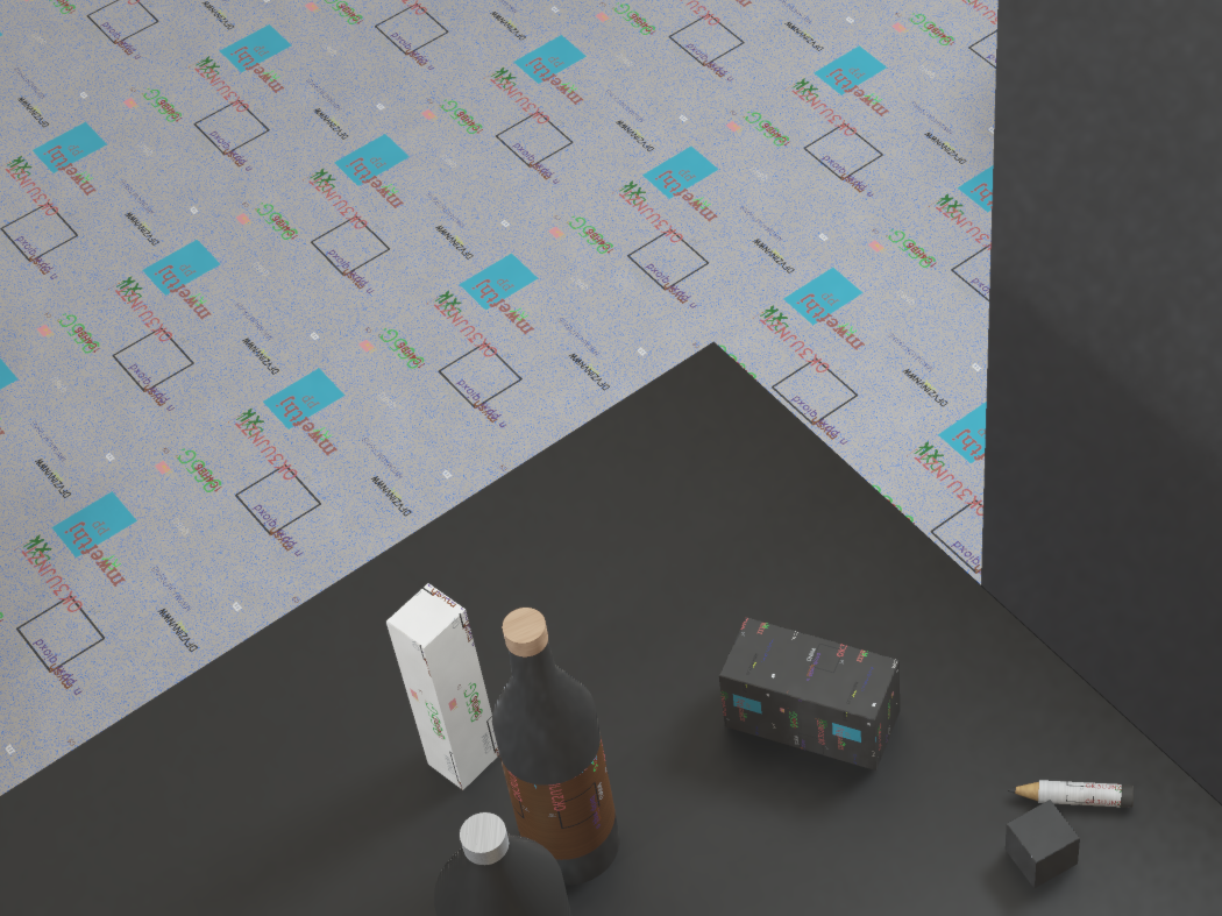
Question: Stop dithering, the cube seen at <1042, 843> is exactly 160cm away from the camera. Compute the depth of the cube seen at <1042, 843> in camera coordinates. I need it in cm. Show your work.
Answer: Depth = 160.0 cm (given)
Answer: 160.0 cm
